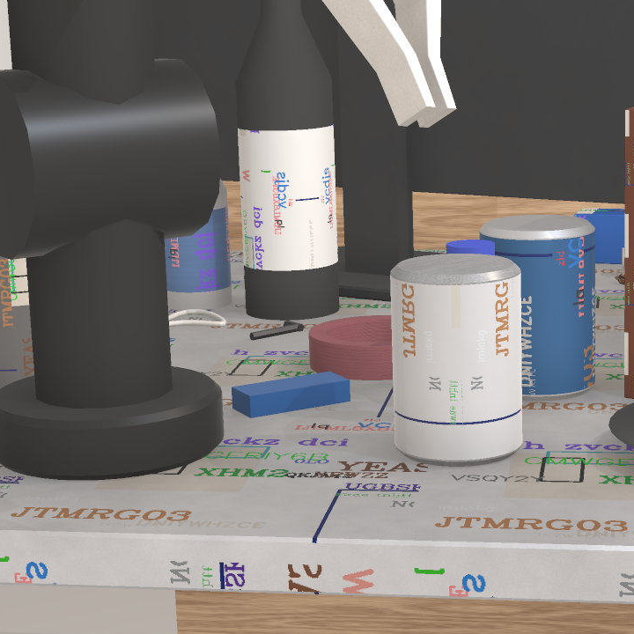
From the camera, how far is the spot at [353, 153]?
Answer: 58 inches
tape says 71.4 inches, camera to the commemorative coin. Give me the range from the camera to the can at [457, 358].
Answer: 37.4 inches
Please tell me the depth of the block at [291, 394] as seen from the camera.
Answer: 43 inches
